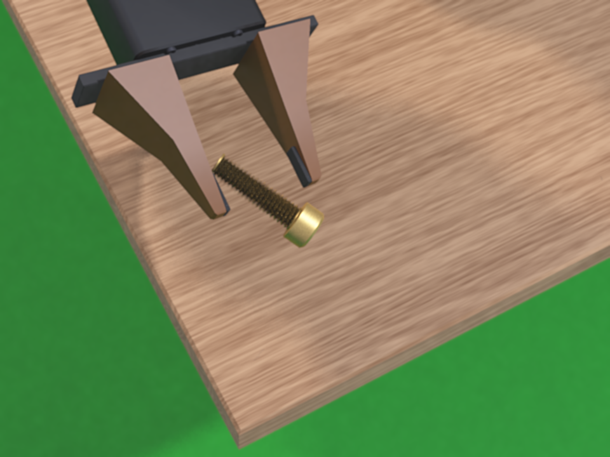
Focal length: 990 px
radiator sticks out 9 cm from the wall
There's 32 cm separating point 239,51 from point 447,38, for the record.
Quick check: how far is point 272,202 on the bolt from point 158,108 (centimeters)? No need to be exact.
9 cm.
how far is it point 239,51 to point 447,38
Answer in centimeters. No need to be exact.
32 cm.
